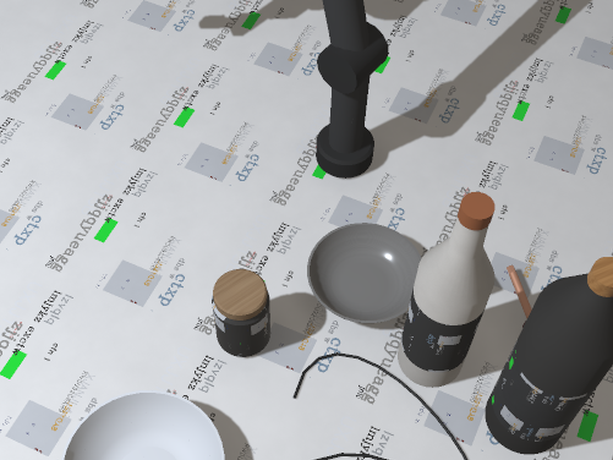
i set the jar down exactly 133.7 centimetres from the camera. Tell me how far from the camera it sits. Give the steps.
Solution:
Distance ≈ 133.7 cm (given)
There's nothing to calculate: the depth is 133.7 cm.
